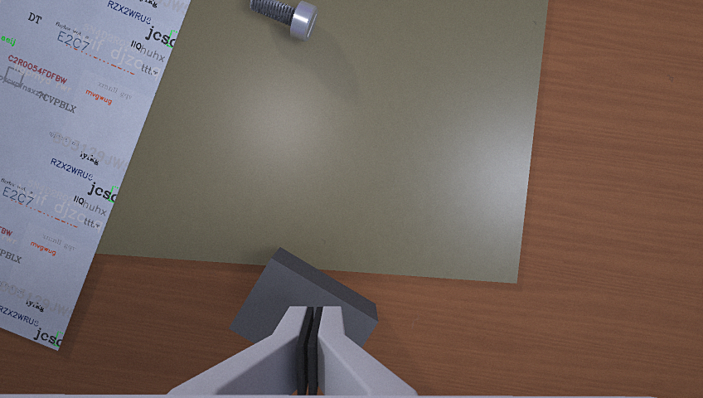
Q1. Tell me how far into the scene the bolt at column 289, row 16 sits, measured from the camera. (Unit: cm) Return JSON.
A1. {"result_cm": 17.9}

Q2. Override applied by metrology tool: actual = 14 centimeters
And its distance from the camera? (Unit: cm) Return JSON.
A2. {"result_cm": 14}

